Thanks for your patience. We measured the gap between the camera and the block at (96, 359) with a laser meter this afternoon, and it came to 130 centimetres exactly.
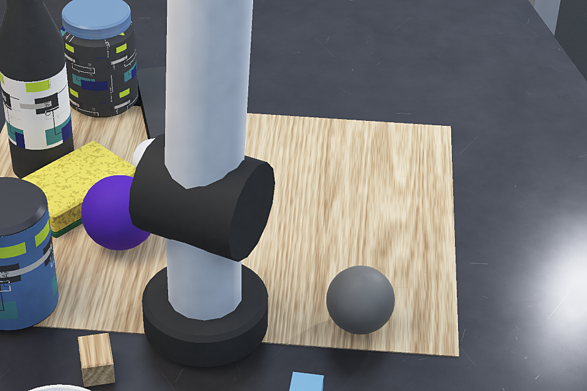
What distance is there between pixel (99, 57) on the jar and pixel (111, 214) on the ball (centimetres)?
28.4
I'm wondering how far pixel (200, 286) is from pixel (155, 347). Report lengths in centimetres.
9.6
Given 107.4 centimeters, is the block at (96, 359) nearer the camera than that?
no
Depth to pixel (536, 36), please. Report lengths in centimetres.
188
